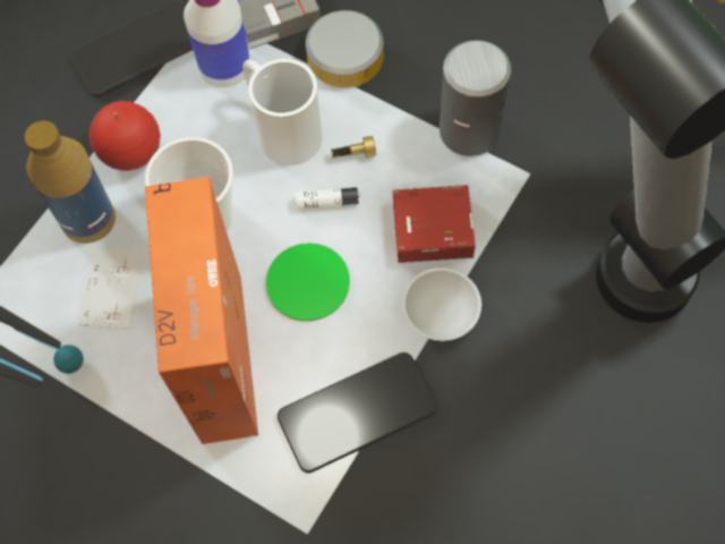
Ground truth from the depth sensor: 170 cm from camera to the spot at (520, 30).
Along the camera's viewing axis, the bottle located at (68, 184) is 142 cm out.
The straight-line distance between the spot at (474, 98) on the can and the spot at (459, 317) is 30 cm.
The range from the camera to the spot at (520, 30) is 170 cm.
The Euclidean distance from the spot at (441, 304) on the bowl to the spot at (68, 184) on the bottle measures 53 cm.
